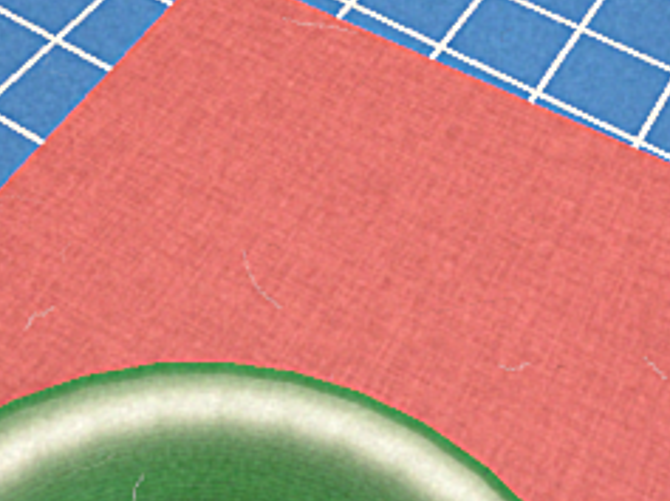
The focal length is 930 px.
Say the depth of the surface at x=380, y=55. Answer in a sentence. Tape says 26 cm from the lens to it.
Relative to the camera, the surface at x=380, y=55 sits at a depth of 26 cm.

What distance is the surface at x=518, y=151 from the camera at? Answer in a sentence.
The distance between the lens and the surface at x=518, y=151 is 24.5 cm.

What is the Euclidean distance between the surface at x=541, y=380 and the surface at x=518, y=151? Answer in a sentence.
The distance from the surface at x=541, y=380 to the surface at x=518, y=151 is 6.5 cm.

